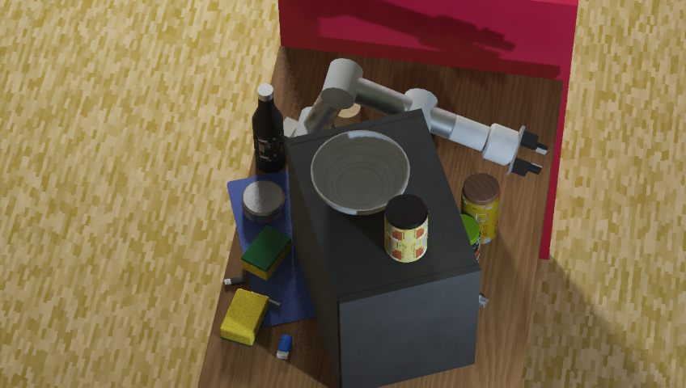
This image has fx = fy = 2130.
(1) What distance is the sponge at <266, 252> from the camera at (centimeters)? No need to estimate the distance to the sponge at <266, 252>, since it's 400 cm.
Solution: It's 400 cm away.
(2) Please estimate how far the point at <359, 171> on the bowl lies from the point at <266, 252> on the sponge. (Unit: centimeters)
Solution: 34 cm
